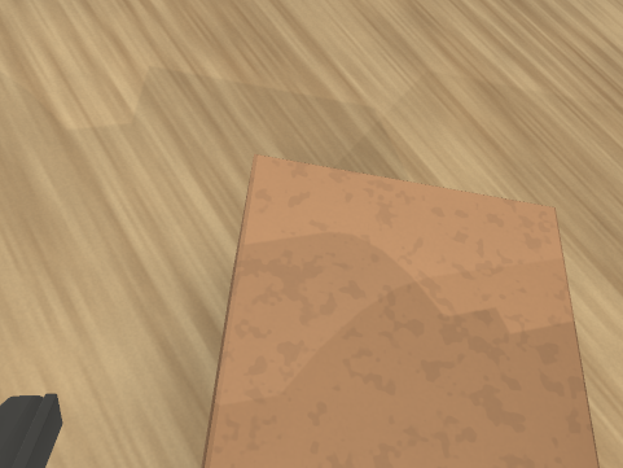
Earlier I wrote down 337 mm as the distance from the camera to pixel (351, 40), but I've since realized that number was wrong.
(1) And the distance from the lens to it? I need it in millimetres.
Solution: Approx. 251 mm
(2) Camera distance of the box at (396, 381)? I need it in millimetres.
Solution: Approx. 123 mm
